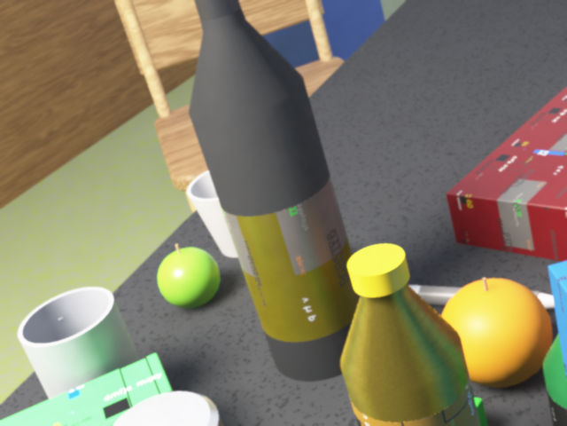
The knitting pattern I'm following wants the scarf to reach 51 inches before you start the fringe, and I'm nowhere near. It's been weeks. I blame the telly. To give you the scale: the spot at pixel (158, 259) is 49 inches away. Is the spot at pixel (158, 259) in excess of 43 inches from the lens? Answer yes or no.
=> Yes
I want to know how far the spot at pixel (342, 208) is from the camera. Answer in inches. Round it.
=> 48 inches
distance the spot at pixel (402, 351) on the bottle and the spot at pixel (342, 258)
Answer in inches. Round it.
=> 12 inches
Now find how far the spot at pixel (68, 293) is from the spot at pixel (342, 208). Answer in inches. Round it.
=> 18 inches
